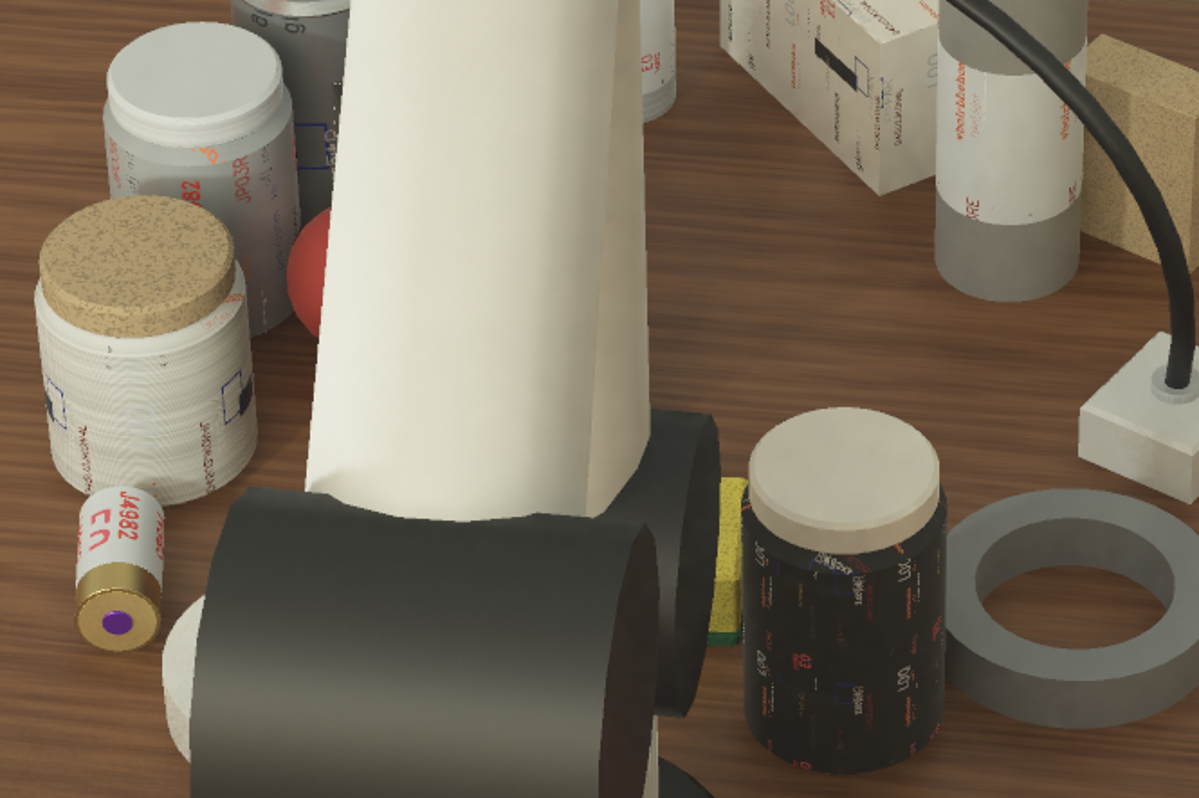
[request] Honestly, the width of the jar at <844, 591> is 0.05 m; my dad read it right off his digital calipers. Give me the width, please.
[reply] 0.05 m
